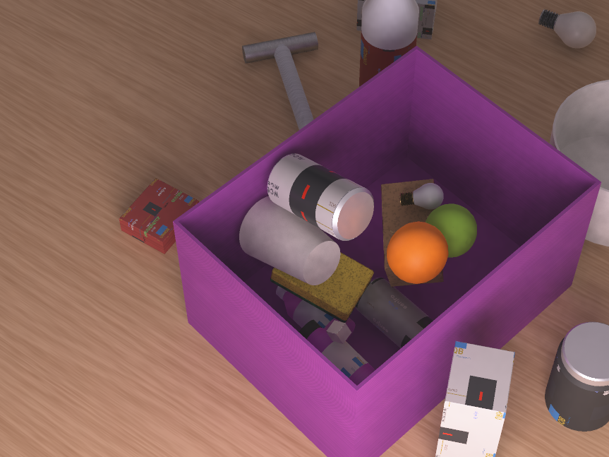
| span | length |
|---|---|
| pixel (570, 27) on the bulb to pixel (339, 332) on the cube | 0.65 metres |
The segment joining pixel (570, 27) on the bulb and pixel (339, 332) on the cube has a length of 0.65 metres.
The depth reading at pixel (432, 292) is 1.67 metres.
